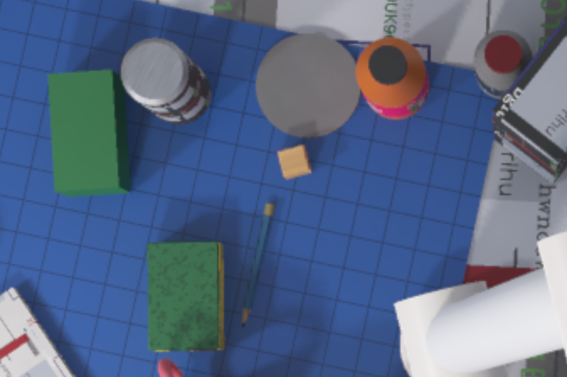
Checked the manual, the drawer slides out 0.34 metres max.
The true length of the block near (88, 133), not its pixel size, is 0.1 metres.
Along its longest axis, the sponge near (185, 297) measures 0.09 metres.
